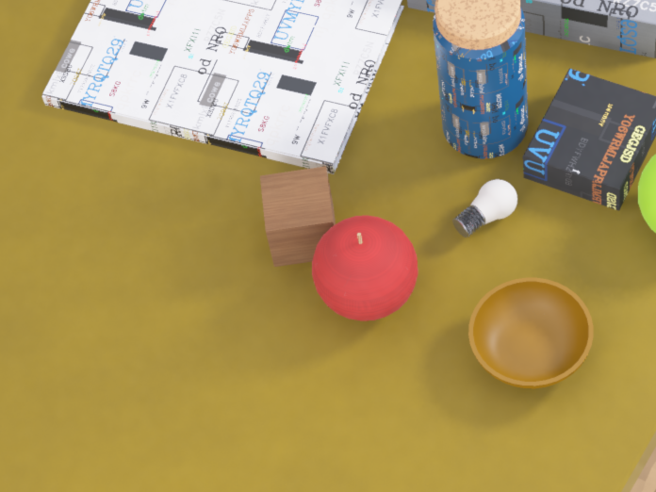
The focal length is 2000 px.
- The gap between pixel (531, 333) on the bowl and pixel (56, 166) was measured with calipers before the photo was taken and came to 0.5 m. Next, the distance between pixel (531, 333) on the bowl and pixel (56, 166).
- 0.5 m.
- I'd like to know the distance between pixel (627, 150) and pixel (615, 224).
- Roughly 0.07 m.
